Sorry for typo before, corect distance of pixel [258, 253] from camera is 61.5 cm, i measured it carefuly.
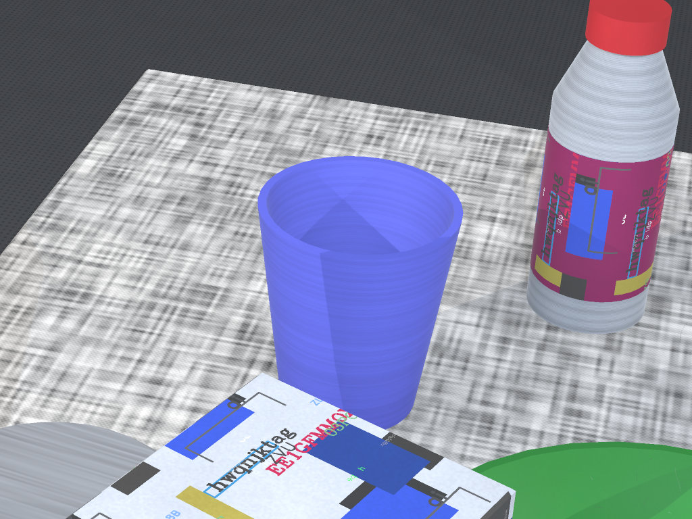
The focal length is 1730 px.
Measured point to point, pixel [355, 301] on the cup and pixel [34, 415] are 11 cm apart.
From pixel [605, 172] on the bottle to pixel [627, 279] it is 4.3 cm.
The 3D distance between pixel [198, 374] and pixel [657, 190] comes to 16 cm.
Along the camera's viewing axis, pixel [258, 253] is 61.5 cm out.
